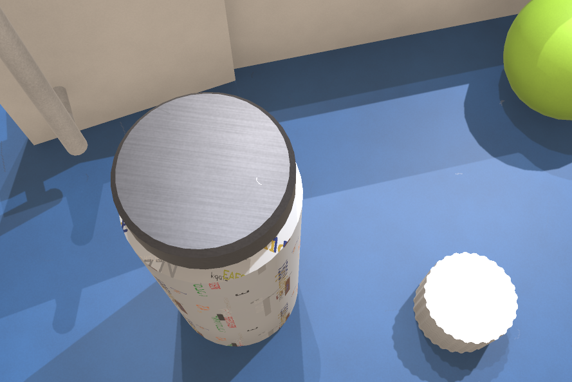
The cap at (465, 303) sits 27 cm from the camera.
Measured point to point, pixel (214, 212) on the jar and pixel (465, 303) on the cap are 16 cm apart.
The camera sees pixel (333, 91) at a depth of 36 cm.
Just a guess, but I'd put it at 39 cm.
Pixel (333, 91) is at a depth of 36 cm.
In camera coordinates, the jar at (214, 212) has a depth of 17 cm.
